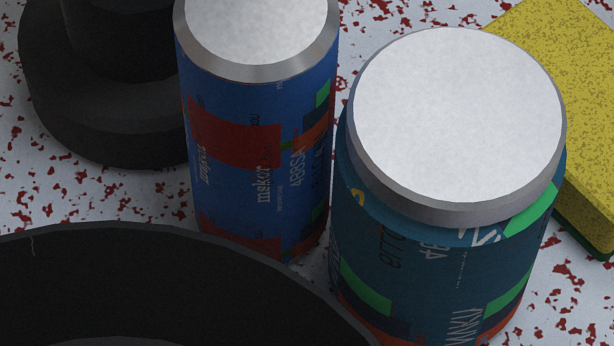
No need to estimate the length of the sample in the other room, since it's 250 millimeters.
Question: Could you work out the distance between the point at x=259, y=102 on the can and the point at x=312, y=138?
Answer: ~38 millimeters

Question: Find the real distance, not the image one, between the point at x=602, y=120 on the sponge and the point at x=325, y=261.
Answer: ~121 millimeters

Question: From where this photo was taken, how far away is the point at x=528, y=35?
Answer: ~550 millimeters

